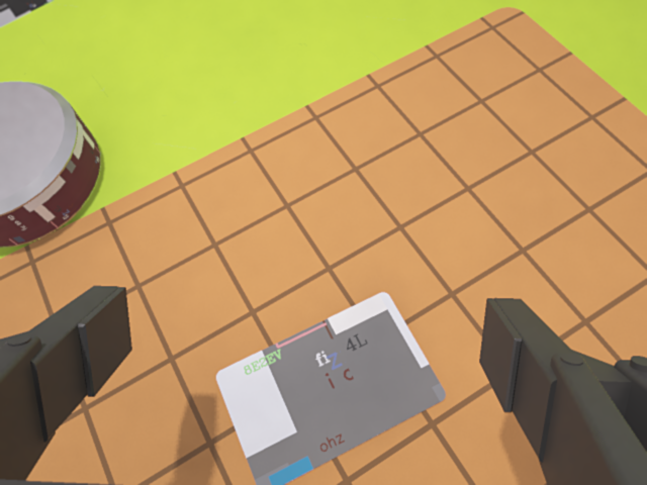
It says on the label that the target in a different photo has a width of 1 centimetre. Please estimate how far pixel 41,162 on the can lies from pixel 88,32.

approximately 13.4 centimetres

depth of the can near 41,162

approximately 23.9 centimetres

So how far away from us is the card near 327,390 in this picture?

approximately 21.8 centimetres

